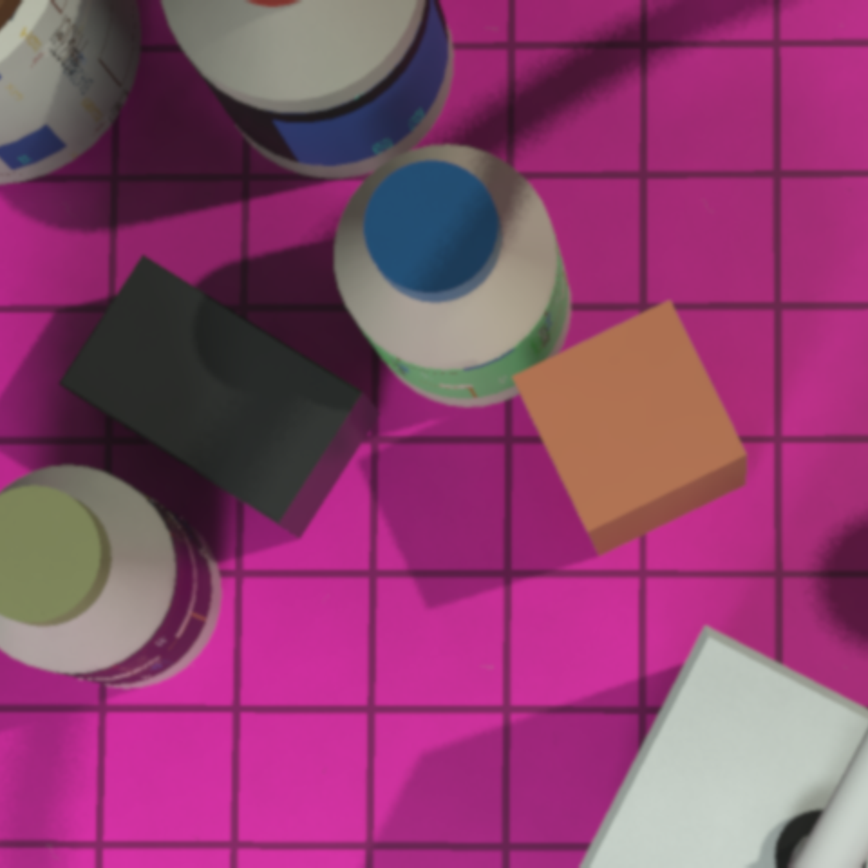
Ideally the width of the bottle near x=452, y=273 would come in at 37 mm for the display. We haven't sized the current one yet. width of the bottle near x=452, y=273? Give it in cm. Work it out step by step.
Distance ≈ 75.1 cm
Edge pixels: (367, 334), (546, 215)
Size in the image = √((546 - 367)² + (334 - 215)²) = 215 px
Focal length ≈ 3260 px
Actual size = distance × size in the image / focal length = 75.1 × 215 / 3260 = 5.0 cm
